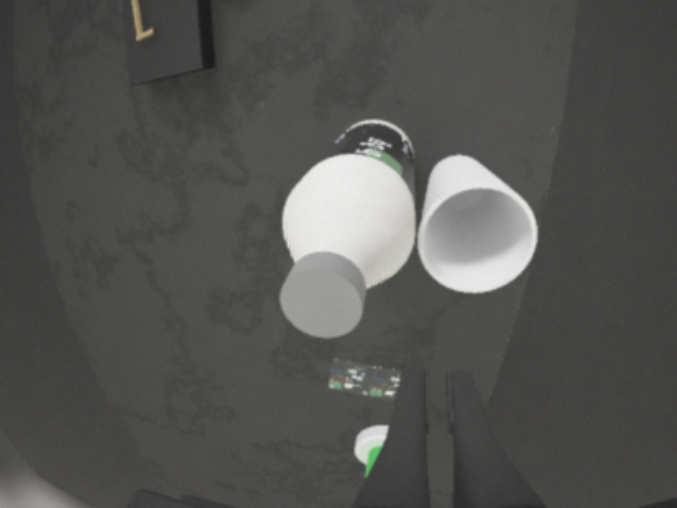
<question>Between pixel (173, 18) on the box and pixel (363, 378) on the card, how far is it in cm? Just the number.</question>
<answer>42.1</answer>
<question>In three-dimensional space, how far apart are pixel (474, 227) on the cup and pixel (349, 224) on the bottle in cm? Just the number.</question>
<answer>17.2</answer>
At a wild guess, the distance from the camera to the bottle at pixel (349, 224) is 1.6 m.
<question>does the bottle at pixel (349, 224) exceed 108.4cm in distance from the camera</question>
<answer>Nope</answer>
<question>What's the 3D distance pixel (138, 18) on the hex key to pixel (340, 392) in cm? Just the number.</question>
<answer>45.5</answer>
